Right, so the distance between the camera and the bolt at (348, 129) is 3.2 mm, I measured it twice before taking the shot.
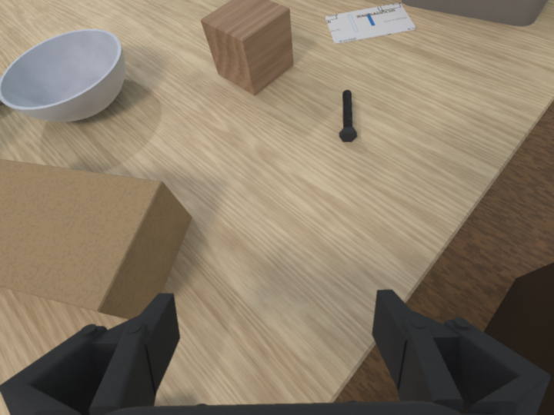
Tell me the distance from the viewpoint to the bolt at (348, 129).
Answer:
It looks closer to 226 mm, so I'd double-check that 3.2 mm.
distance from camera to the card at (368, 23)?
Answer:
311 mm, roughly.
